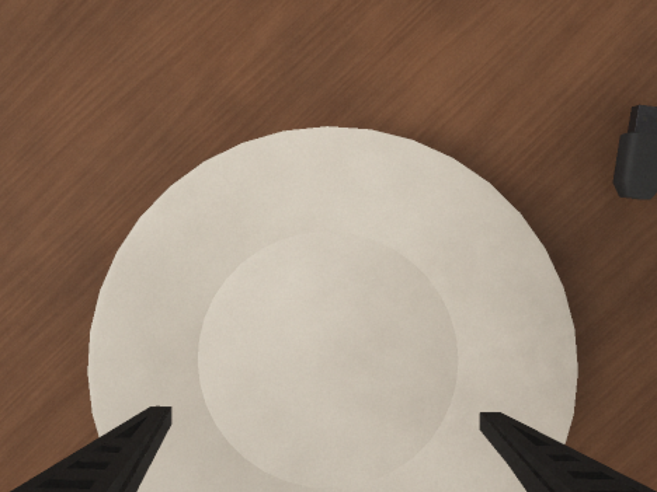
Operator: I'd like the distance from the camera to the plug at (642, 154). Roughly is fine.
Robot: 20 centimeters.
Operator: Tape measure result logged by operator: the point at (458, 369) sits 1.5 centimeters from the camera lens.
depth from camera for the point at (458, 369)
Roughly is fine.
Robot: It looks closer to 20 centimeters, so I'd double-check that 1.5 centimeters.
